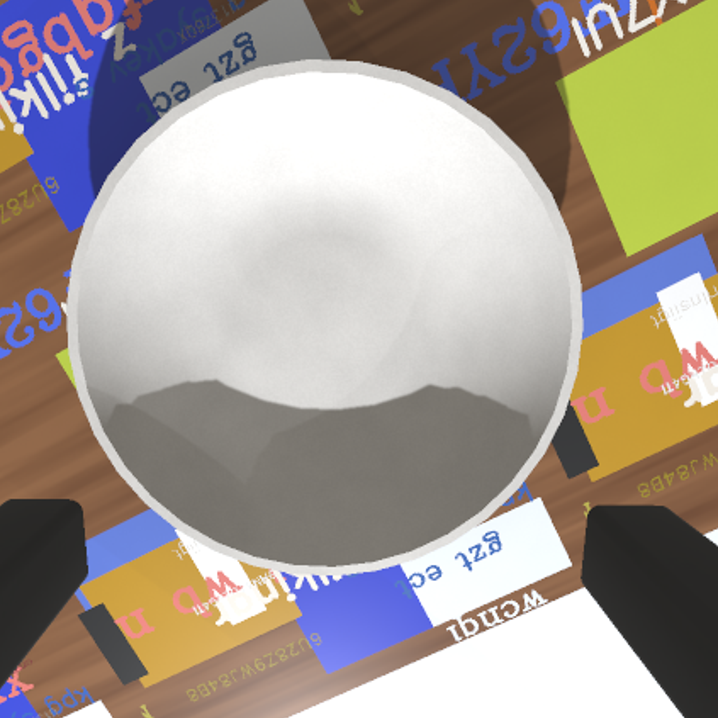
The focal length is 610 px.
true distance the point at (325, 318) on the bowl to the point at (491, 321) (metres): 0.05
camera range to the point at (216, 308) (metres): 0.19
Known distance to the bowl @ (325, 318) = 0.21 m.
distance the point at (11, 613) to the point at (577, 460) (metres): 0.19
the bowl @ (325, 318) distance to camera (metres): 0.21
